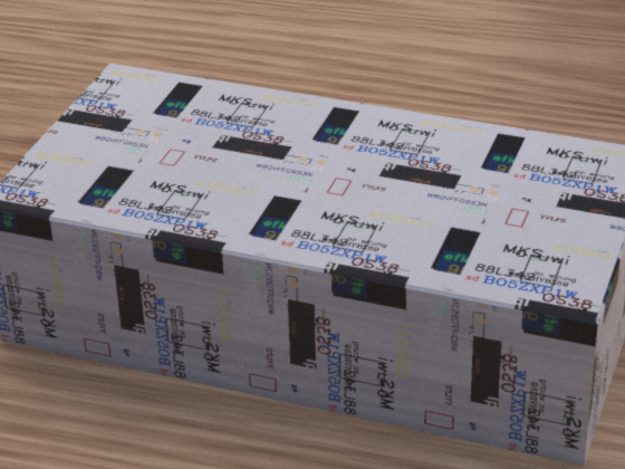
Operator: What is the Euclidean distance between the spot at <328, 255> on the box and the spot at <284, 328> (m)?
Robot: 0.026 metres.
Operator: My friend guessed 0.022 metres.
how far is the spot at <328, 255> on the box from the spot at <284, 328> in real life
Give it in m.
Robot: 0.026 metres.
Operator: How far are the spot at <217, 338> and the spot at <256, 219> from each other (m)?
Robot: 0.036 metres.
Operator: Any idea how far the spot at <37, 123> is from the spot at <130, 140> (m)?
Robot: 0.116 metres.
